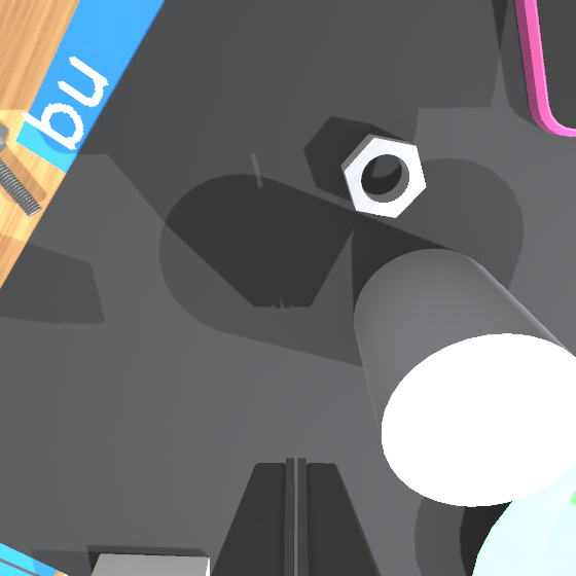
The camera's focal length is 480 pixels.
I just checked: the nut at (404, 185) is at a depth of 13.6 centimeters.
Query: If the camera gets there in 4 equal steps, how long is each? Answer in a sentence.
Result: That comes to 3.4 centimeters.
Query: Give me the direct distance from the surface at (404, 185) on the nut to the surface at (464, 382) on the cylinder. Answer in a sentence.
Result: Going straight from the surface at (404, 185) on the nut to the surface at (464, 382) on the cylinder covers 5.9 centimeters.
